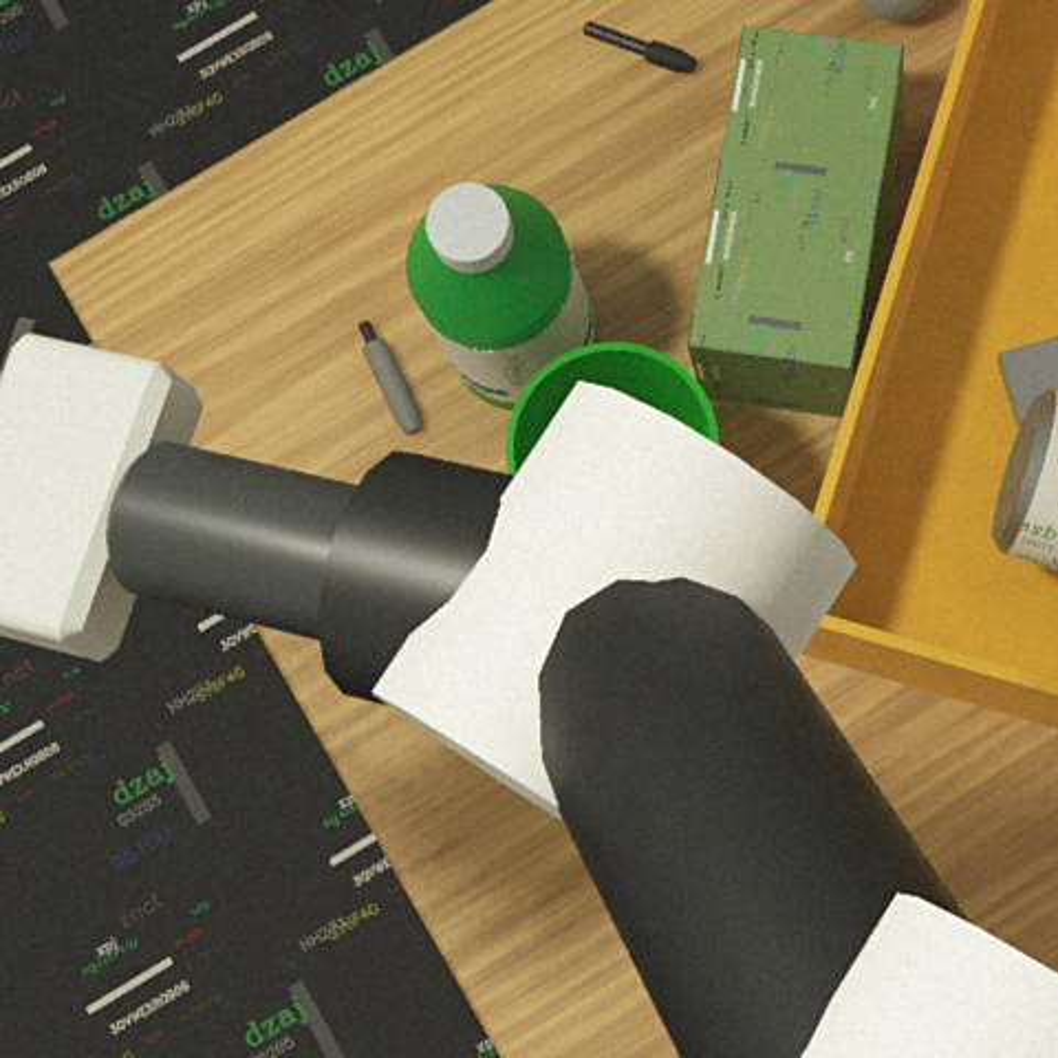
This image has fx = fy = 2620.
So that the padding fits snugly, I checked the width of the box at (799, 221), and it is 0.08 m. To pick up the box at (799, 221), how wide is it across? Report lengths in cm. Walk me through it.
Real span = 8.0 cm (from the question)
There's nothing to calculate: the width is 8.0 cm.
